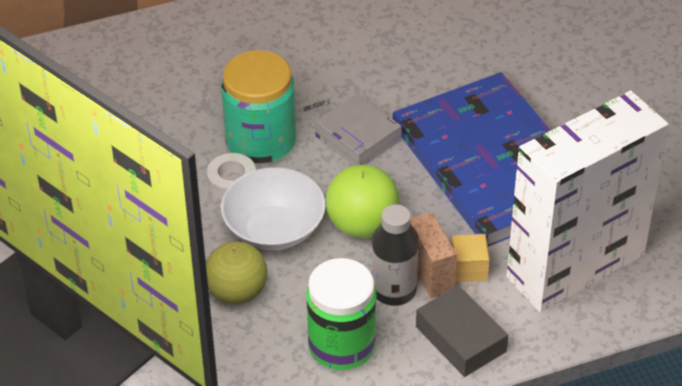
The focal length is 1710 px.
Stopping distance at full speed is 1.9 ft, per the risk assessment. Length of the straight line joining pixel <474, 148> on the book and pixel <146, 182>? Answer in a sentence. The 3D distance between pixel <474, 148> on the book and pixel <146, 182> comes to 2.1 ft.
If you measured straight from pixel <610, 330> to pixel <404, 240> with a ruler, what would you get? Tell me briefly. Going straight from pixel <610, 330> to pixel <404, 240> covers 0.8 ft.
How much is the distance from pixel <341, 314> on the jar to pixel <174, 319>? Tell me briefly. Straight-line distance, pixel <341, 314> on the jar to pixel <174, 319>: 0.7 ft.
